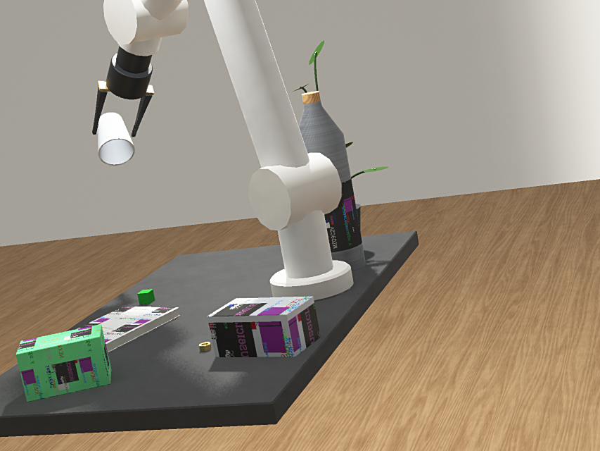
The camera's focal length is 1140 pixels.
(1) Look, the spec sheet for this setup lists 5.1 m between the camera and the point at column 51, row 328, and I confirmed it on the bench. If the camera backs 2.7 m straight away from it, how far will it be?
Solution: 7.8 m.
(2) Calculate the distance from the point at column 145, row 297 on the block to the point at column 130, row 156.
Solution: 0.34 m.
